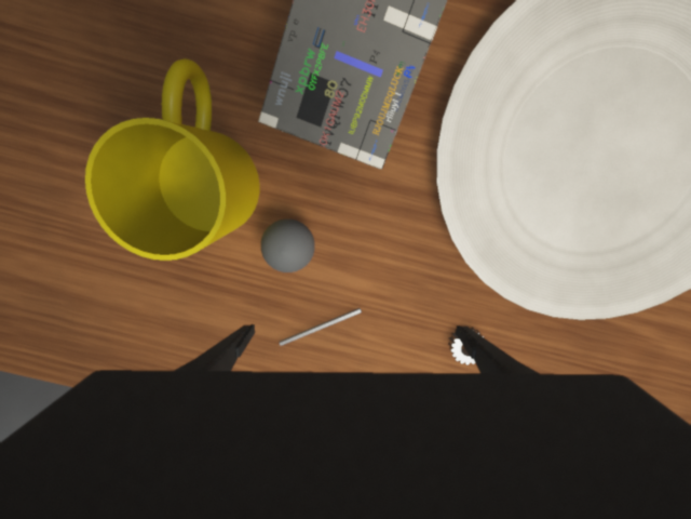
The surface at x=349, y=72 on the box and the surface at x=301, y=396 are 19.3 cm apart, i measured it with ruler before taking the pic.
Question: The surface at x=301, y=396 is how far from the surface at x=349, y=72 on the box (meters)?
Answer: You said it's 0.193 meters.

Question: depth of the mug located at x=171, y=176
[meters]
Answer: It's 0.248 meters away.

